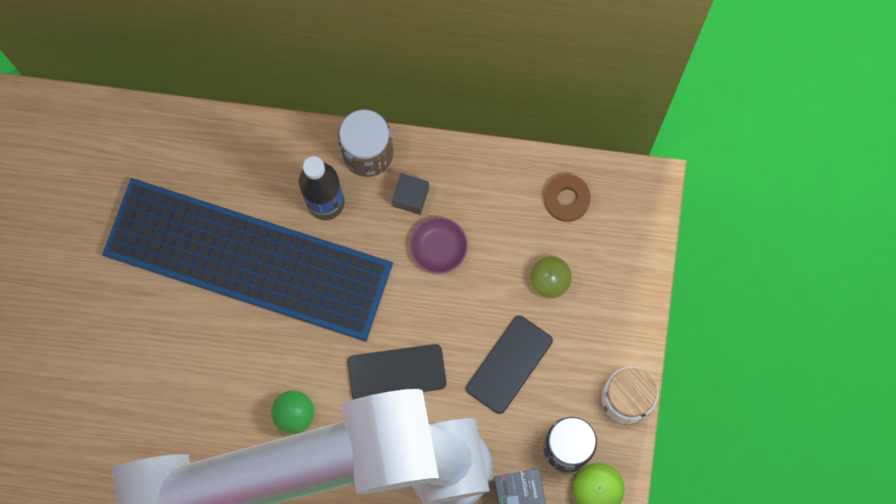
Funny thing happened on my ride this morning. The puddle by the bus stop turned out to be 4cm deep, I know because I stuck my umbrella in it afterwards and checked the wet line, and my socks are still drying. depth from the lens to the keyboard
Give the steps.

Real size ≈ 43.3 cm
Edges: (116, 216), (379, 302)
Apparent size = √((379 − 116)² + (302 − 216)²) = 277 px
Focal length ≈ 1780 px
Depth = focal length × real size ÷ apparent size = 1780 × 43.3 ÷ 277 = 278.2 cm
